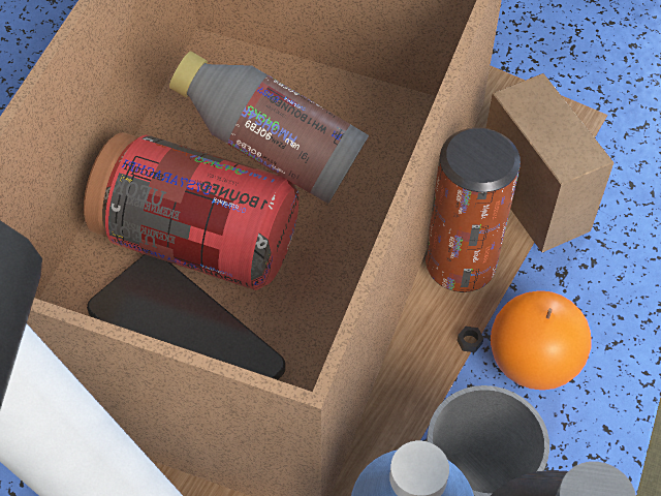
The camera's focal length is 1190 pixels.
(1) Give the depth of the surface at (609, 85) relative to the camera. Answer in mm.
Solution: 991
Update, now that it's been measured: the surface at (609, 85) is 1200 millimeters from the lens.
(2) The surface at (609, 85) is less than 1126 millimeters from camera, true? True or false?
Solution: False
